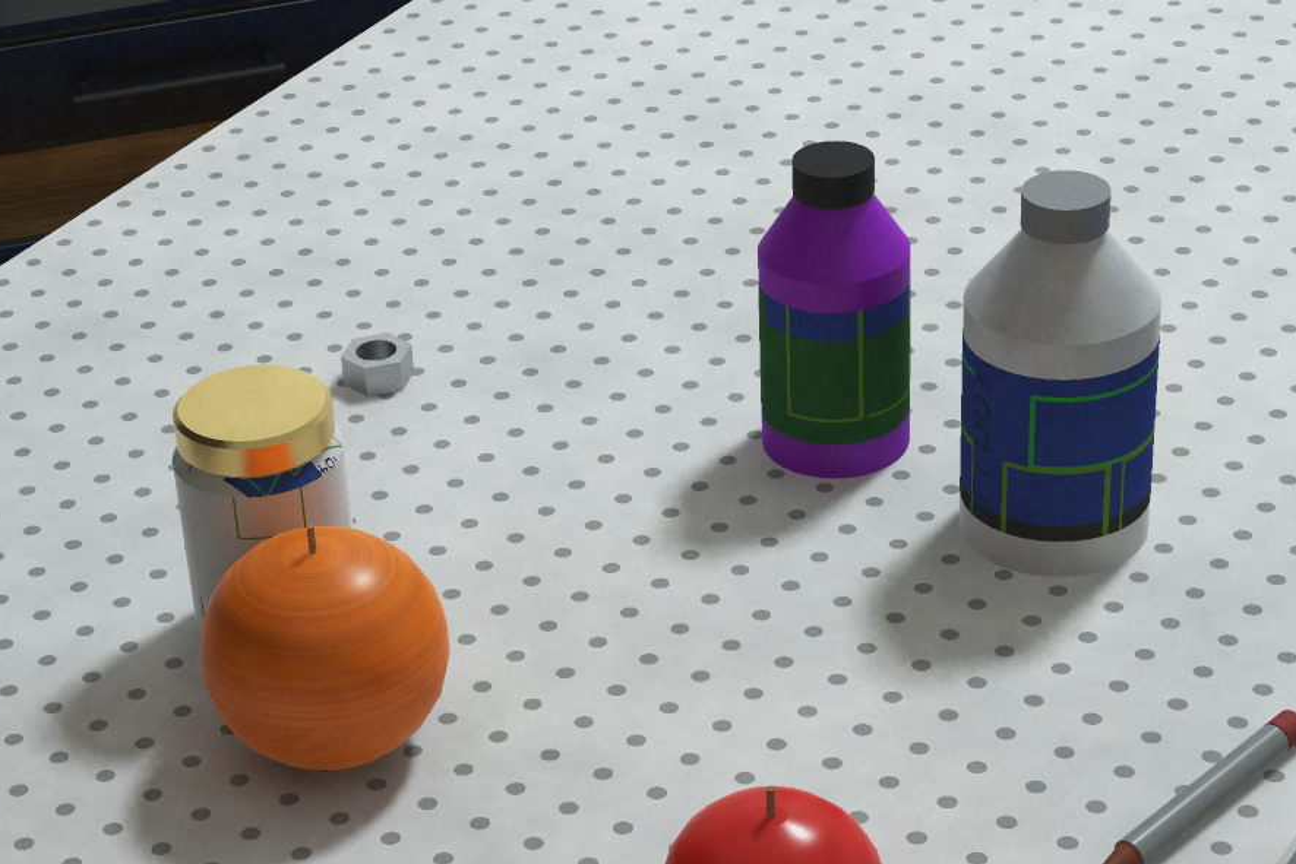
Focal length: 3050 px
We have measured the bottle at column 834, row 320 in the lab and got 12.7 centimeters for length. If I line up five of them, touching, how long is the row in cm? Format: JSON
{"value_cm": 63.5}
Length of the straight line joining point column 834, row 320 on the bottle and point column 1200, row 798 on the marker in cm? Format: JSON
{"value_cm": 24.1}
